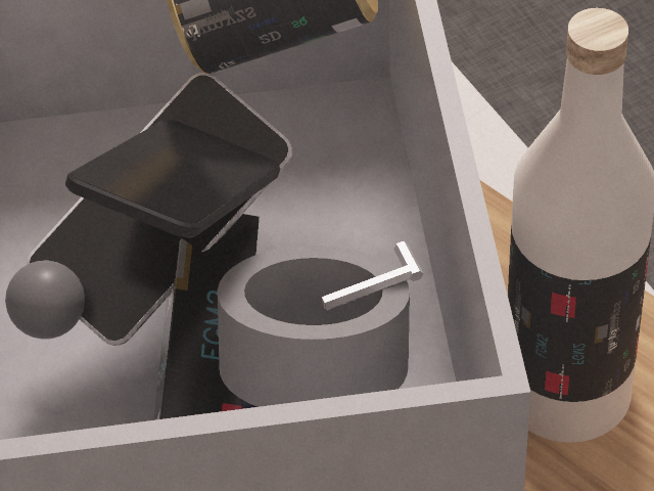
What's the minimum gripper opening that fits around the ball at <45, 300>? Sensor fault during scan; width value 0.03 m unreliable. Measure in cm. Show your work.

Distance ≈ 135.7 cm
Endpoints: (17, 327), (72, 272)
Size in the image = √((72 - 17)² + (327 - 272)²) = 78 px
Focal length ≈ 2400 px
Actual size = distance × size in the image / focal length = 135.7 × 78 / 2400 = 4.4 cm
